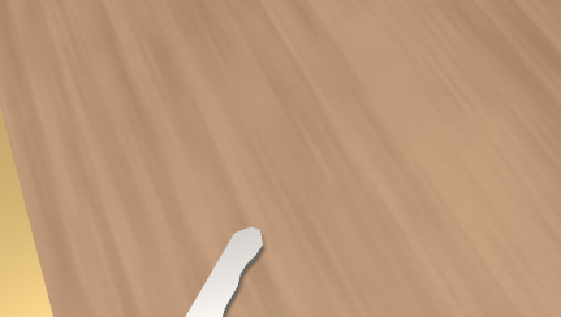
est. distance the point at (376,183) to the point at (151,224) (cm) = 5.5
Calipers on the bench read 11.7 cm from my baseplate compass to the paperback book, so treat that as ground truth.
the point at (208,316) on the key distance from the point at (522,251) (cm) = 7.1
